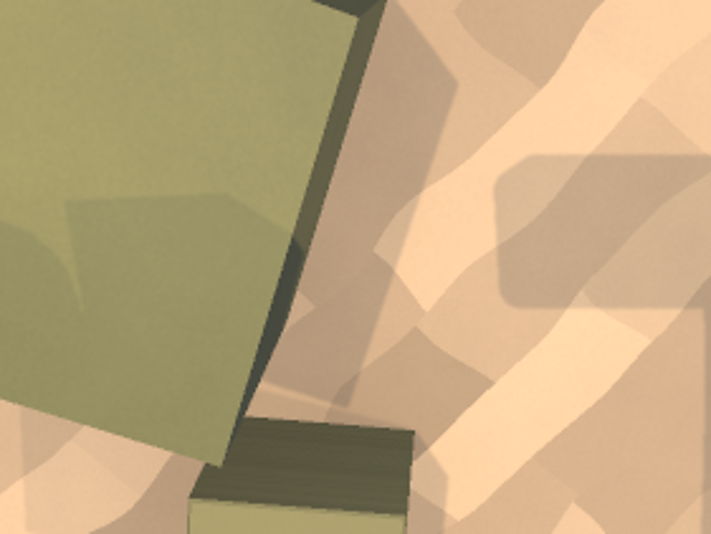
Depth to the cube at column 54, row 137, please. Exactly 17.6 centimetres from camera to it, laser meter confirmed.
17.6 centimetres.
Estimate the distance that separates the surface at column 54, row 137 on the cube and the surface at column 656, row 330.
Roughly 13.8 centimetres.
